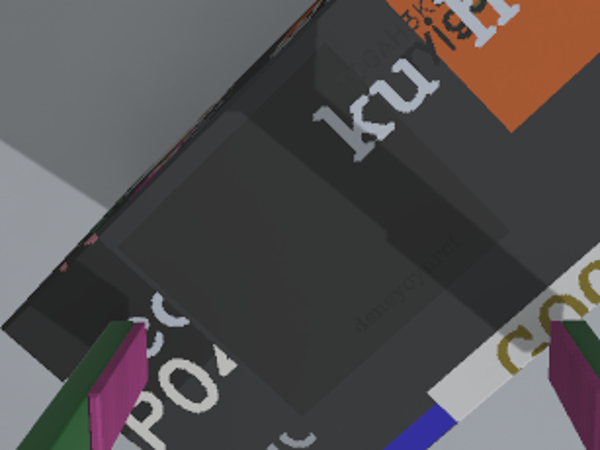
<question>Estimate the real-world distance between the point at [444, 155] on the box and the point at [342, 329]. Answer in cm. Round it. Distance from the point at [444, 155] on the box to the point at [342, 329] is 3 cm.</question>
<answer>Using the given value, 3 cm.</answer>
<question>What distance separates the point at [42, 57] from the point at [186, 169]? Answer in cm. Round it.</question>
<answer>Straight line: 10 cm.</answer>
